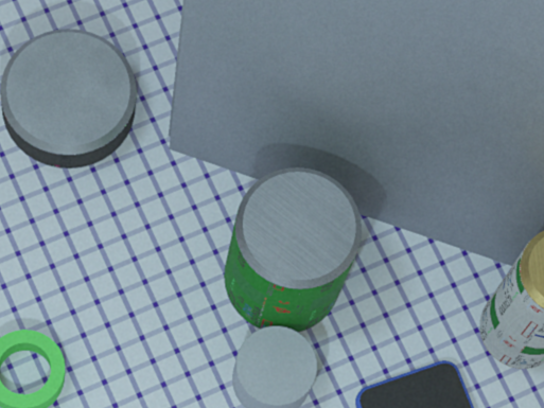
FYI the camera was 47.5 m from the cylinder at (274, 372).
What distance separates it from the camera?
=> That 47.5 m doesn't fit this picture. I'd estimate 47.5 in.
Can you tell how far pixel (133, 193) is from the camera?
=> 50.1 in
